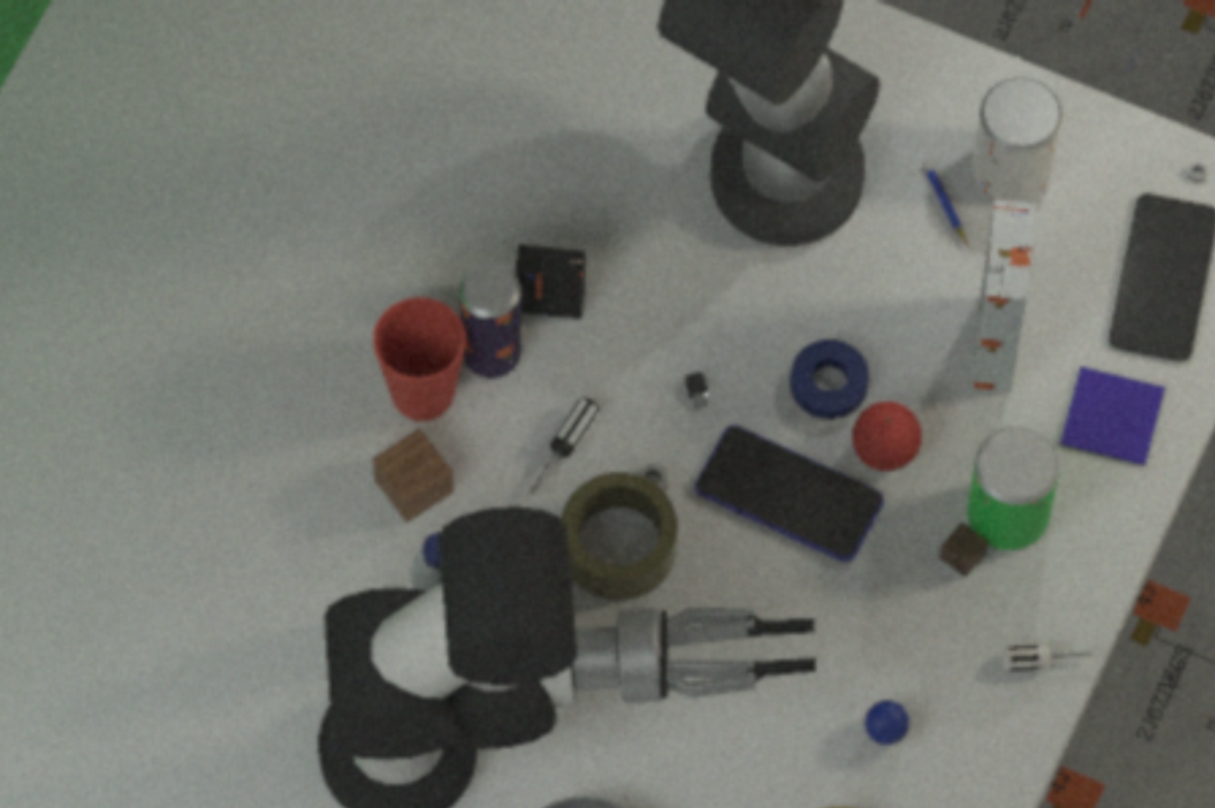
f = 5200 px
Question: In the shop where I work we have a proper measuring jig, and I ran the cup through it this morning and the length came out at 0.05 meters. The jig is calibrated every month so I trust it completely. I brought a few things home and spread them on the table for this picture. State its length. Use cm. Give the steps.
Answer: Real size = 5.0 cm (from the question)
No estimate is needed, so the answer is 5.0 cm.
